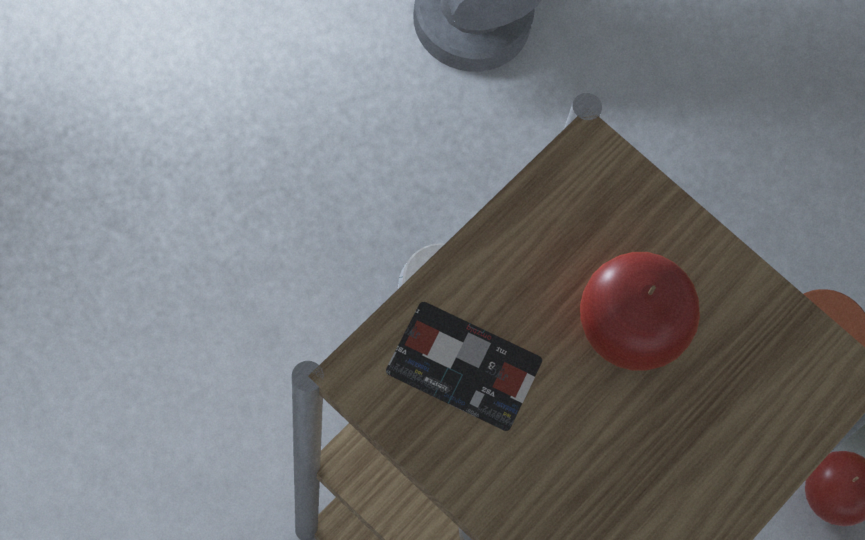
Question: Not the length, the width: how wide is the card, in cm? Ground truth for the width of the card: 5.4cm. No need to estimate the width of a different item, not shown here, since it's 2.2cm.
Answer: You said it's 5.4cm.

